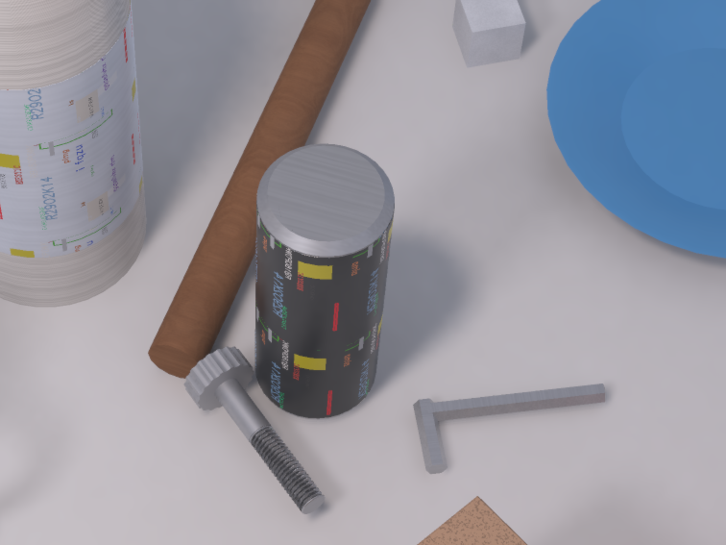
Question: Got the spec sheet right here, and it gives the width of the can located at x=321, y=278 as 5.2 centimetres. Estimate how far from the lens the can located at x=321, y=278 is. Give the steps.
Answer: True span = 5.2 cm, as given
Endpoints: (255, 280), (385, 282)
Span in pixels = √((385 − 255)² + (282 − 280)²) = 130 px
Focal length ≈ 2010 px
Distance from the camera = focal length × true span ÷ span in pixels = 2010 × 5.2 ÷ 130 = 80.4 cm
